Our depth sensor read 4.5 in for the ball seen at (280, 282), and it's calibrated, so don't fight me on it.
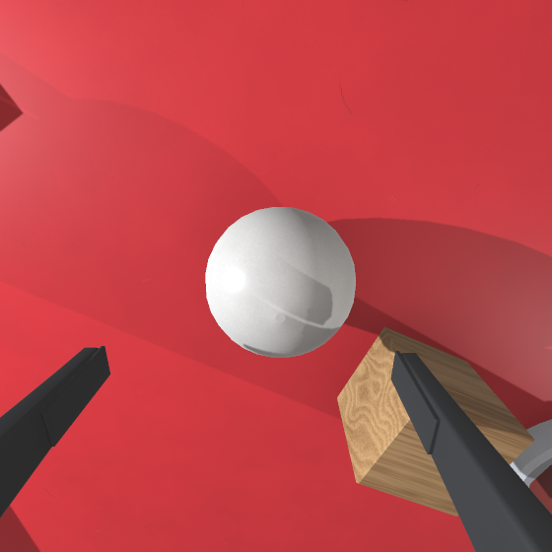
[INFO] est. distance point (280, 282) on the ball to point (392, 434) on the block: 3.7 in
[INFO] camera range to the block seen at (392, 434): 5.9 in
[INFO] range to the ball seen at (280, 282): 4.5 in
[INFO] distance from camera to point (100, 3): 5.4 in
